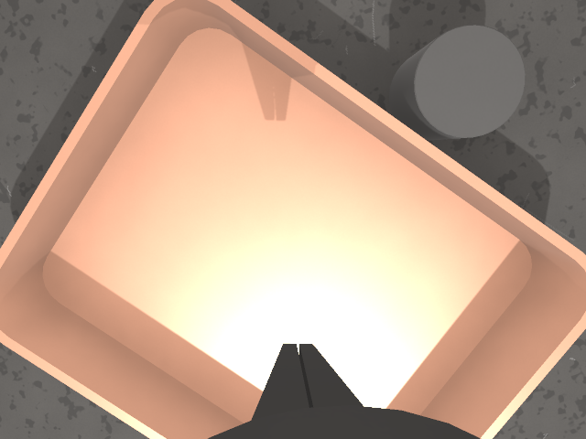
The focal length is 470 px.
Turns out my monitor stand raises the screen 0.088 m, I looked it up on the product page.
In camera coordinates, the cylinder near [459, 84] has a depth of 0.193 m.
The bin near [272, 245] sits 0.245 m from the camera.
